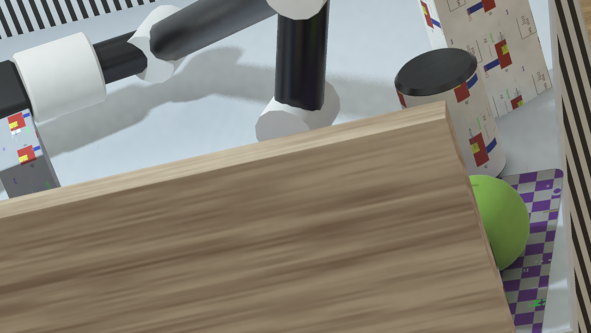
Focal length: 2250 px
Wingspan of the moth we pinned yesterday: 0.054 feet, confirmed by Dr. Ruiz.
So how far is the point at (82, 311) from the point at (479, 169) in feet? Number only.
2
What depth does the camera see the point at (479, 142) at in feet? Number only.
6
